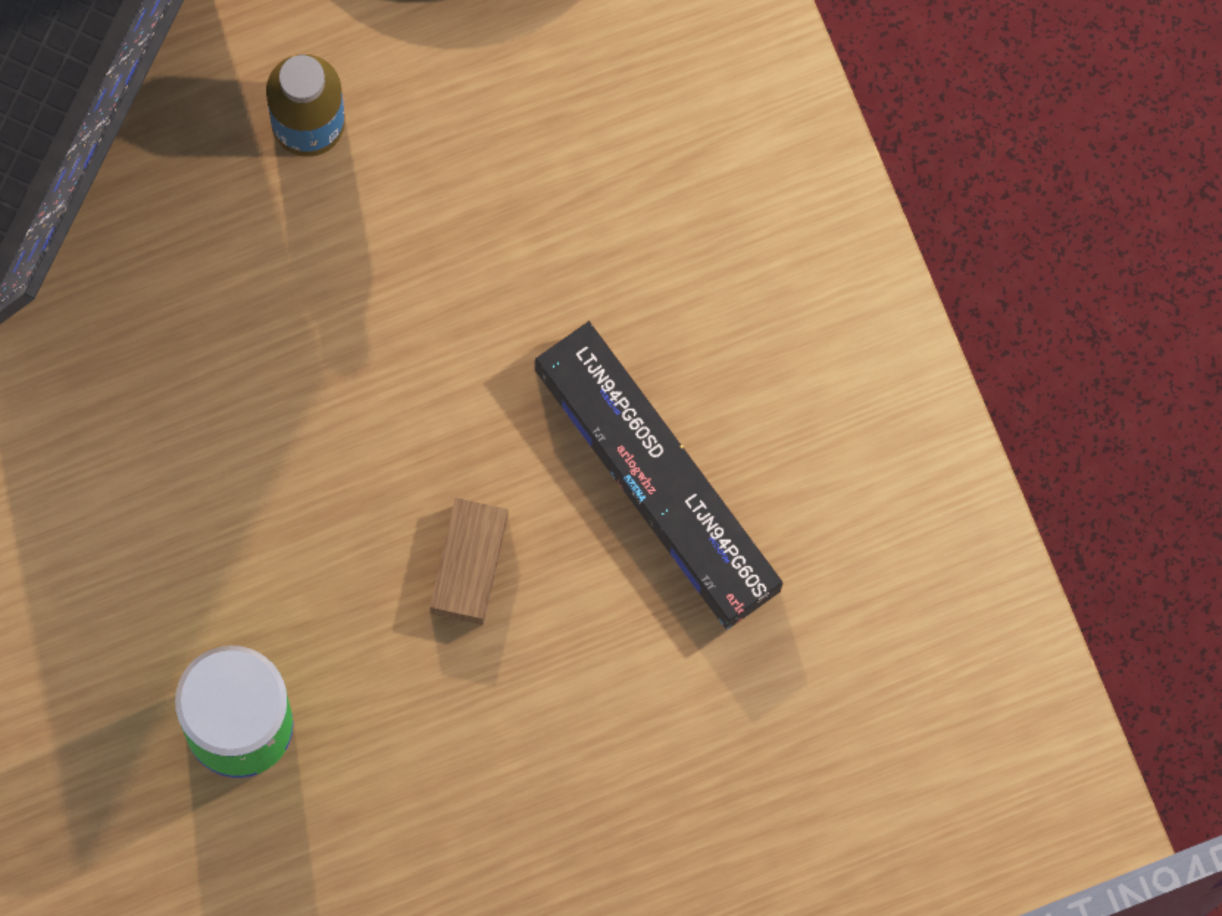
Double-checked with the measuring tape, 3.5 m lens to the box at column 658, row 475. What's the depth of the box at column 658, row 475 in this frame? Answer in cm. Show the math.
Depth = 350.0 cm (given)
Answer: 350.0 cm
